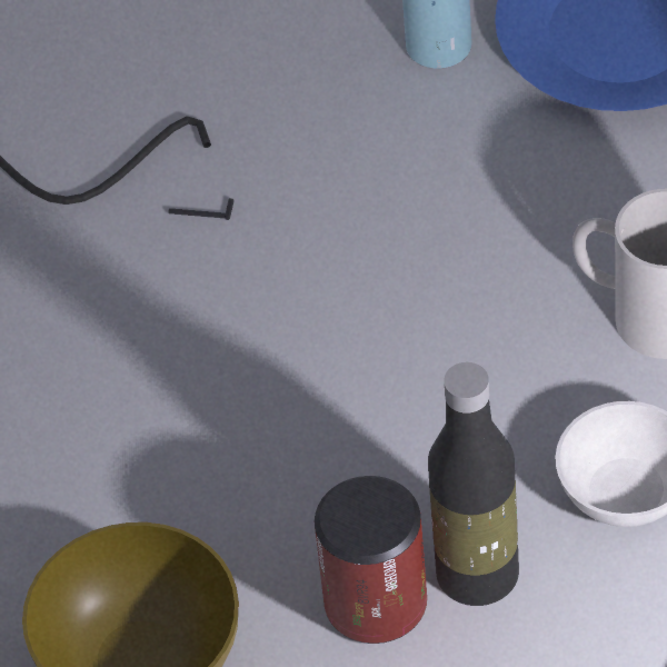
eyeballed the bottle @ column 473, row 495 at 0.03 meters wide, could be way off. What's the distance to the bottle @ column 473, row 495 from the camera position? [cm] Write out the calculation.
Real size ≈ 6.0 cm
Edge pixels: (429, 486), (515, 481)
Apparent size = √((515 − 429)² + (486 − 481)²) = 86 px
Focal length ≈ 3600 px
Distance from the camera = focal length × real size / apparent size = 3600 × 6.0 / 86 = 251.2 cm
